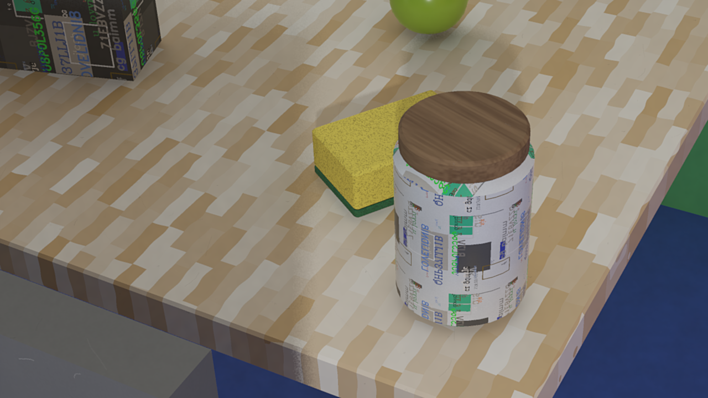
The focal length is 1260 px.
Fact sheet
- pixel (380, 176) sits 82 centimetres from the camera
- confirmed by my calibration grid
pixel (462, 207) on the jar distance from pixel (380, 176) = 14.4 centimetres
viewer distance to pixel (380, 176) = 82 centimetres
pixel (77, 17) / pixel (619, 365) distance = 115.9 centimetres
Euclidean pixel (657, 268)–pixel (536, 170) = 122.9 centimetres
